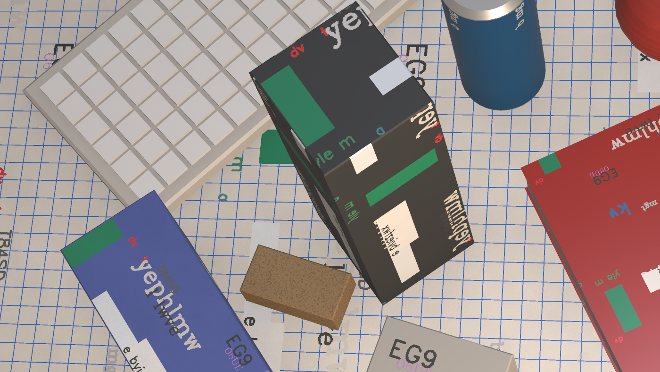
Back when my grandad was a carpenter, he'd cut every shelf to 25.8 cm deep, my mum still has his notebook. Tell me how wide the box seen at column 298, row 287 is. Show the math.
Distance ≈ 116.0 cm
Endpoints: (289, 314), (306, 259)
Apparent size = √((306 − 289)² + (314 − 259)²) = 58 px
Focal length ≈ 1930 px
Actual size = distance × apparent size / focal length = 116.0 × 58 / 1930 = 3.5 cm
